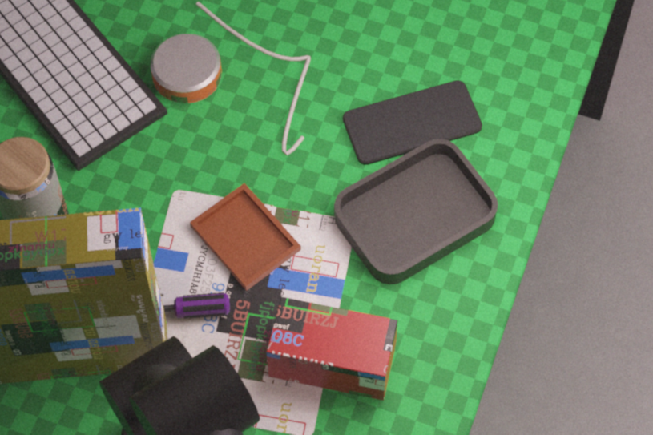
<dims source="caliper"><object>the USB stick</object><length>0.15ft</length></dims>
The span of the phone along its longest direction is 0.5ft.
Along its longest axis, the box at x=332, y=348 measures 0.4ft.
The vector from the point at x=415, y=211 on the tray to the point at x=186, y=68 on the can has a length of 1.1ft.
